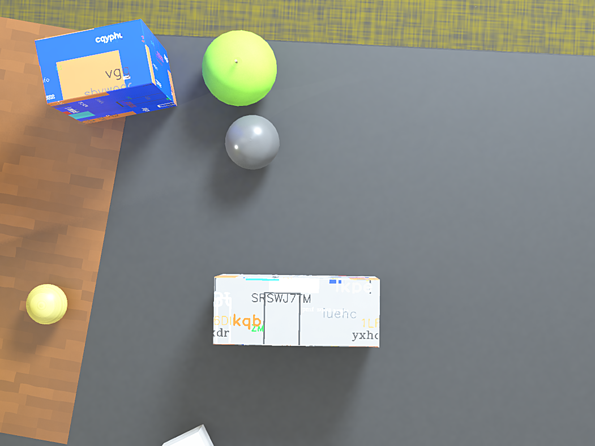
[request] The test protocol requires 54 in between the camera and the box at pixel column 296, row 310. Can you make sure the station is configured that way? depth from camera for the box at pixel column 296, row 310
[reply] 40 in
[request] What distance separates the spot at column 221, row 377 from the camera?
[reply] 43.8 in
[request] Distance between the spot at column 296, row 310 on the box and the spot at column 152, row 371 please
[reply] 7.9 in
